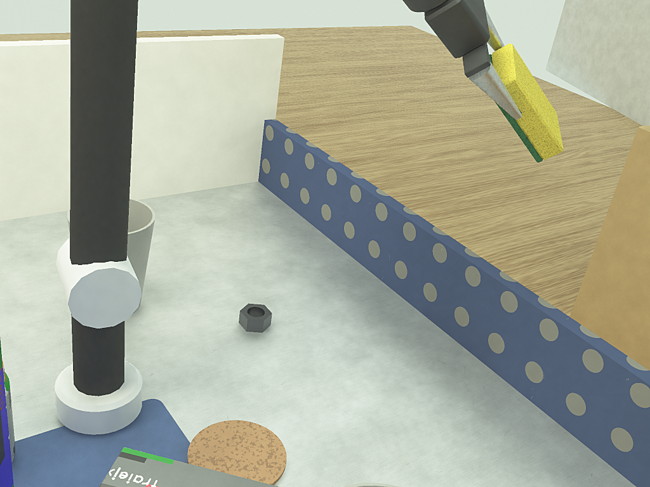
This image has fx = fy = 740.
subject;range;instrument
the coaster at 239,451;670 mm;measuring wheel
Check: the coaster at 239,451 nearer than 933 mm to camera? Yes.
